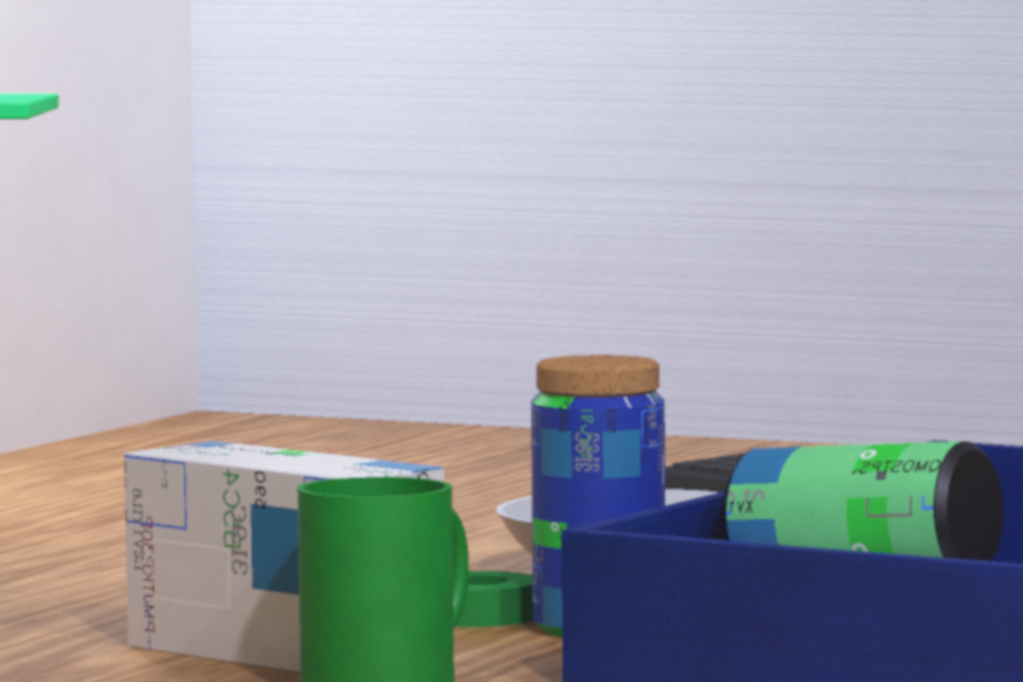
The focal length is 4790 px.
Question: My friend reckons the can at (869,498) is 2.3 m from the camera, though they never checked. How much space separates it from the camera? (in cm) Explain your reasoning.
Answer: Real span ≈ 5.1 cm
Edges: (860, 551), (868, 445)
Apparent span = √((868 - 860)² + (551 - 445)²) = 106 px
Distance from the camera = focal length · real span / apparent span = 4790 · 5.1 / 106 = 230.5 cm
